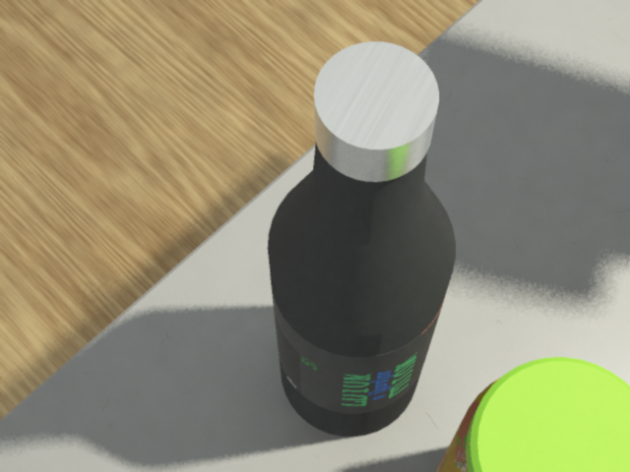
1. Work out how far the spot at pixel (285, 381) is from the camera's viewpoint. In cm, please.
That's 44.2 cm.
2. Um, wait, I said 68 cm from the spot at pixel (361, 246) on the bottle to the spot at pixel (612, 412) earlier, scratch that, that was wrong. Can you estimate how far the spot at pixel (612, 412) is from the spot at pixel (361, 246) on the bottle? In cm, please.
About 9.9 cm.
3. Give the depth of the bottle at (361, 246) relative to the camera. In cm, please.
Roughly 30.5 cm.
